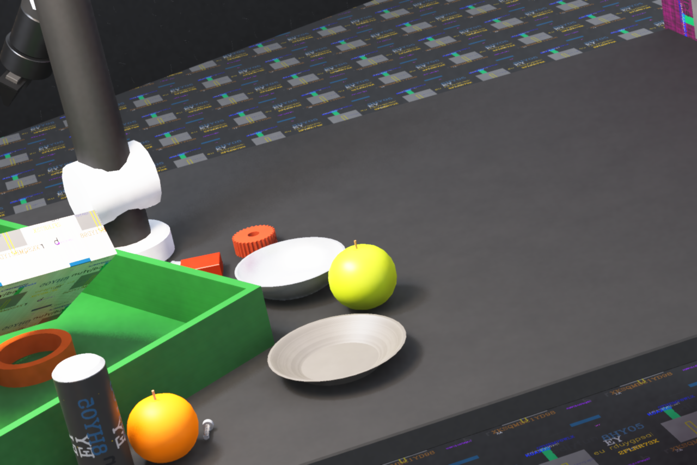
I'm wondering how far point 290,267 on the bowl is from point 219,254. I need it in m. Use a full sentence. The distance from point 290,267 on the bowl to point 219,254 is 0.11 metres.
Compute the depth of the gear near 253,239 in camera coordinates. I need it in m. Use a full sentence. The depth of the gear near 253,239 is 2.09 metres.
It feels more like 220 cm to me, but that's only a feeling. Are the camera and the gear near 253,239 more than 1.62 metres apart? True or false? True.
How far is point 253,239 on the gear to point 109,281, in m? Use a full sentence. The 3D distance between point 253,239 on the gear and point 109,281 comes to 0.2 metres.
